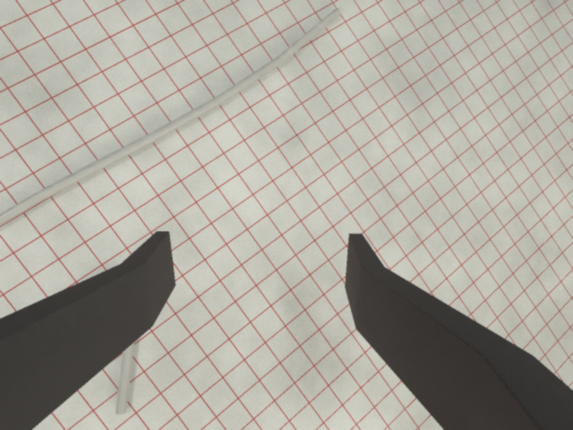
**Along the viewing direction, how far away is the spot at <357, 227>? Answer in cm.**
22.2

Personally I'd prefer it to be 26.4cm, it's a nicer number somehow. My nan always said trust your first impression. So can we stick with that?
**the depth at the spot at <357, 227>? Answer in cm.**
22.2

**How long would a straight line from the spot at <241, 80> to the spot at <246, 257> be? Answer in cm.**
10.7

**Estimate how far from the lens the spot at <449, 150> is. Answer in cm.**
24.3

